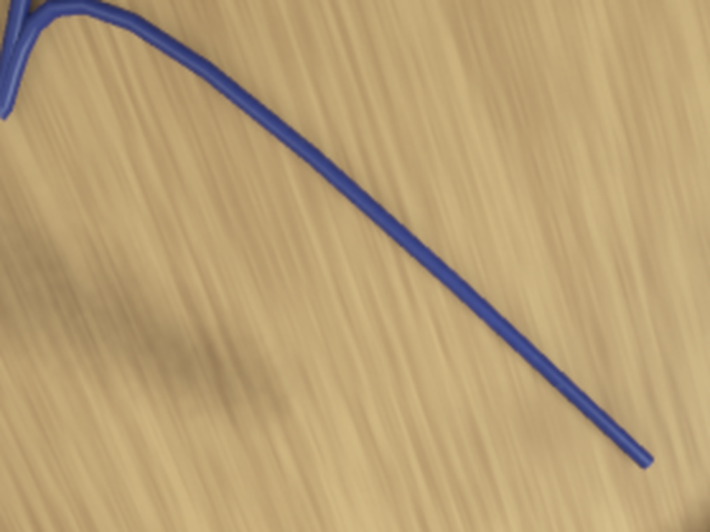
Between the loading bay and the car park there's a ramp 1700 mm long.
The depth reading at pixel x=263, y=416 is 163 mm.
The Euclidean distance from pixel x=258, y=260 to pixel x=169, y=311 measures 18 mm.
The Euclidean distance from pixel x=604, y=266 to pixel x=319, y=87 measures 57 mm.
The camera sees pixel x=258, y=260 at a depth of 159 mm.
